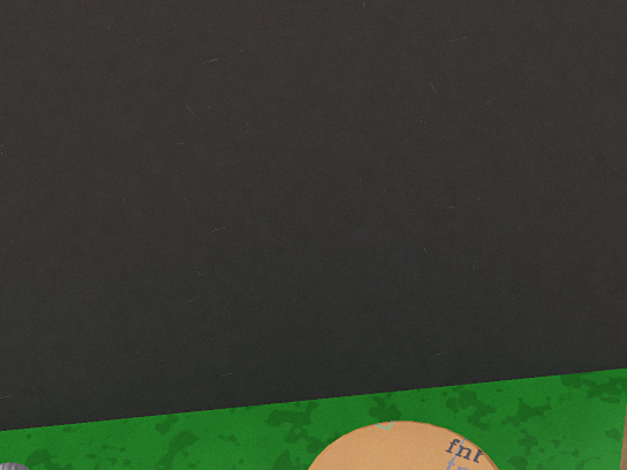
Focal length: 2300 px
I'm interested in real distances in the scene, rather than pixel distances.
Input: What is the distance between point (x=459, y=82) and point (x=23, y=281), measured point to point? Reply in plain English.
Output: The vector from point (x=459, y=82) to point (x=23, y=281) has a length of 0.164 m.
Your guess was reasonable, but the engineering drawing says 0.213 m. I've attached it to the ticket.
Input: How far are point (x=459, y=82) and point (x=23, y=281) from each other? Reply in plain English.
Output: The Euclidean distance from point (x=459, y=82) to point (x=23, y=281) measures 0.213 m.
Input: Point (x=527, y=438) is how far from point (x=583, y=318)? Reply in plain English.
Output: The segment joining point (x=583, y=318) and point (x=527, y=438) has a length of 0.062 m.
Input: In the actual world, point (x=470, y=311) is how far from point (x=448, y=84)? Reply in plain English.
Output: Going straight from point (x=470, y=311) to point (x=448, y=84) covers 0.149 m.
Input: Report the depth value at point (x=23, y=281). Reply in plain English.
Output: The depth of point (x=23, y=281) is 1.009 m.
